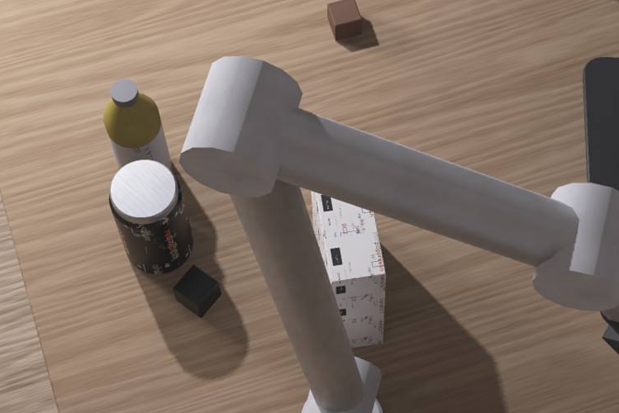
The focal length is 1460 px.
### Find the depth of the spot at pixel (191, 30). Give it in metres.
The depth of the spot at pixel (191, 30) is 1.911 metres.

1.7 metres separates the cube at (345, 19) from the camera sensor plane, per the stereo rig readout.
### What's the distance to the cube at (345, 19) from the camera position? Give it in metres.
The distance from the camera to the cube at (345, 19) is 1.7 metres.

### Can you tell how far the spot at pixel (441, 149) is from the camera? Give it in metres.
Seen from the camera, the spot at pixel (441, 149) lies at a depth of 1.659 metres.

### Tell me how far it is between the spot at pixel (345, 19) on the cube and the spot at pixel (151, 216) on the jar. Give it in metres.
The 3D distance between the spot at pixel (345, 19) on the cube and the spot at pixel (151, 216) on the jar comes to 0.374 metres.

